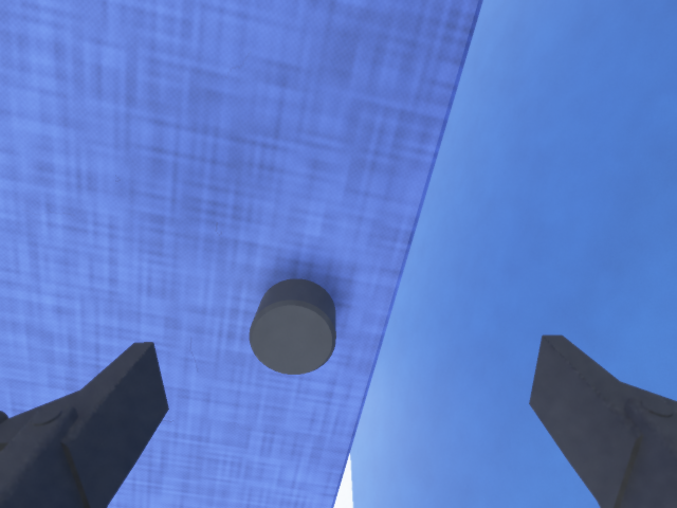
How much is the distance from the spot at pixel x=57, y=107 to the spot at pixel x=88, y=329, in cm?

roughly 8.6 centimetres

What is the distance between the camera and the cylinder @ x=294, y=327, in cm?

roughly 12.7 centimetres

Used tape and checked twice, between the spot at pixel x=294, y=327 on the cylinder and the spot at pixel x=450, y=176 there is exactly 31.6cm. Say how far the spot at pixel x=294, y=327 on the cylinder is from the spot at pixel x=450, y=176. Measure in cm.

31.6 centimetres

